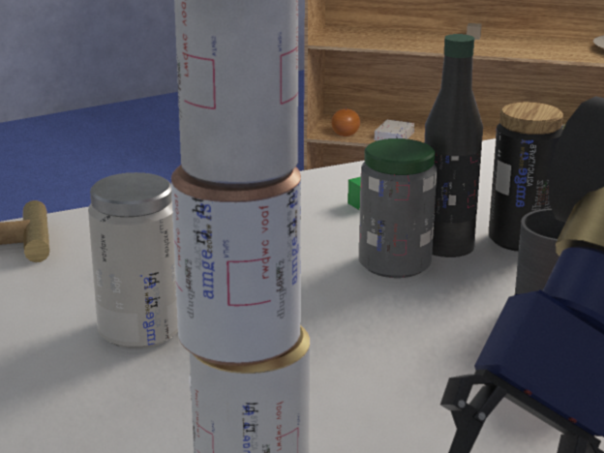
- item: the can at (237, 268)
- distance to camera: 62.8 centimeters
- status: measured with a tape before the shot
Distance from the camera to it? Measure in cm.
62.8 centimeters.
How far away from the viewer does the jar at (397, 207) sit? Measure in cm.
112.7 centimeters.
